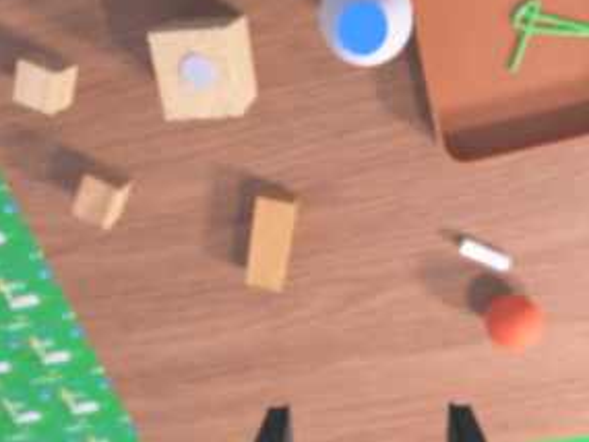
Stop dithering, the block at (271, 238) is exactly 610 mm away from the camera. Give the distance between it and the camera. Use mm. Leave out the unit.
610
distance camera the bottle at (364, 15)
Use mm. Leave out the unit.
370
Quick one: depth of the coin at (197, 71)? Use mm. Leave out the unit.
507
